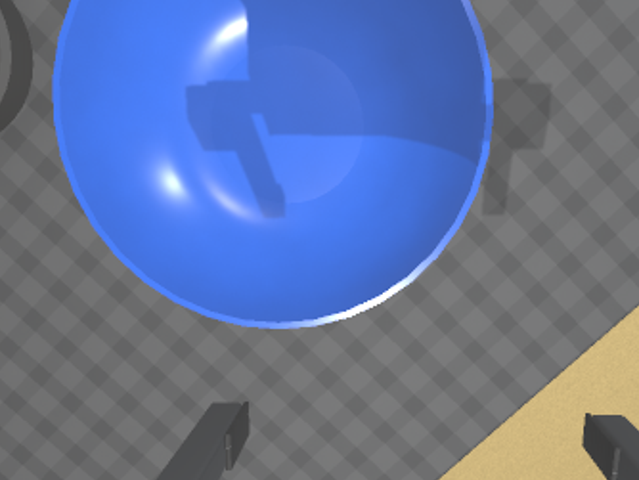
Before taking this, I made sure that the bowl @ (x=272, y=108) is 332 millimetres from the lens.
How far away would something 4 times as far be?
1328 millimetres.
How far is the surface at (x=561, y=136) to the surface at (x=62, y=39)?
About 282 millimetres.
